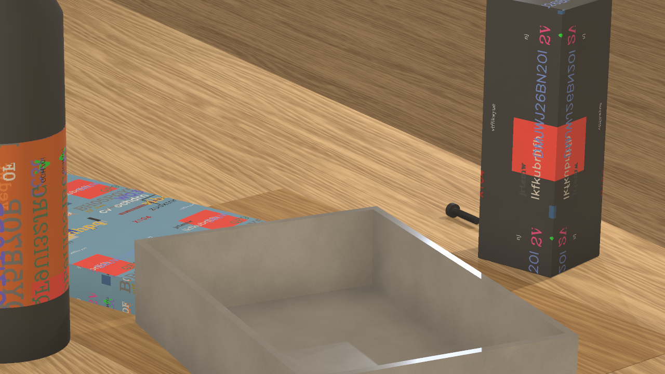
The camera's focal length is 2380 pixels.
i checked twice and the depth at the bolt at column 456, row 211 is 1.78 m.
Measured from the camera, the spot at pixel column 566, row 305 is 1.61 m away.
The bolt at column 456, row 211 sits 1.78 m from the camera.
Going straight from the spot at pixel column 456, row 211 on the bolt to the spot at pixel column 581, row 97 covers 0.18 m.
